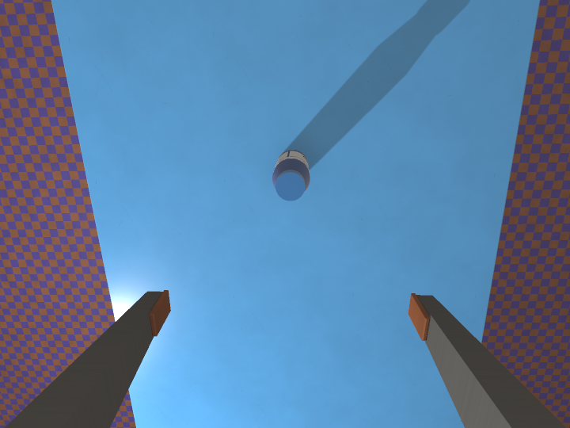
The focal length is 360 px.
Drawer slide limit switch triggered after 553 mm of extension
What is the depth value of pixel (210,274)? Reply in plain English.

Along the camera's viewing axis, pixel (210,274) is 533 mm out.

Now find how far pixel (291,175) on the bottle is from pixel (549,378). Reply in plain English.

A string stretched from pixel (291,175) on the bottle to pixel (549,378) would measure 1840 mm.

